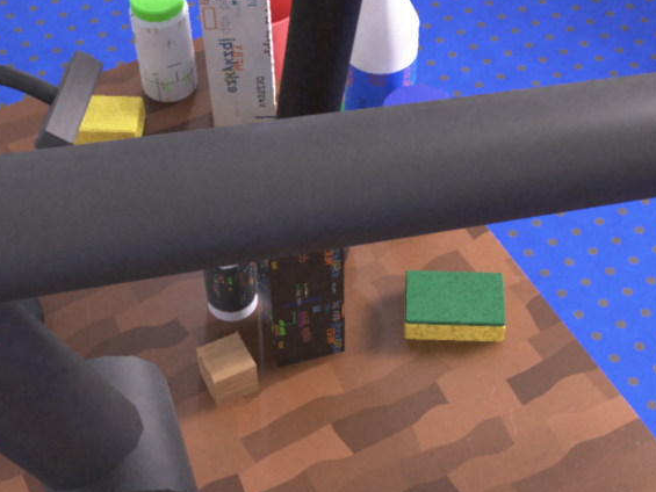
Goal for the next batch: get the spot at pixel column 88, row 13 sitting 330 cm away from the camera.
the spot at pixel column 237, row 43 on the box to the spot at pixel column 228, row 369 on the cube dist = 37 cm.
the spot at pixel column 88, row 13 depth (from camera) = 282 cm.
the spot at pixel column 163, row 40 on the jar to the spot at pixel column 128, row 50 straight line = 145 cm.
